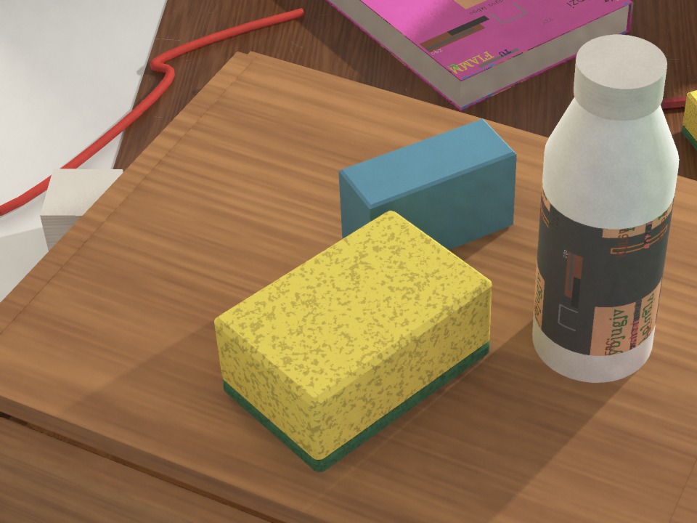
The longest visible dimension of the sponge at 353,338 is 9.6 cm.
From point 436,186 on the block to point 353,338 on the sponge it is 8.8 cm.
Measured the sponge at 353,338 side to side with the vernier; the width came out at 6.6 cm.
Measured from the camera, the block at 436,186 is 59.8 cm away.
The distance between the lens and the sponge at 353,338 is 53.7 cm.
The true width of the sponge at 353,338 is 6.6 cm.
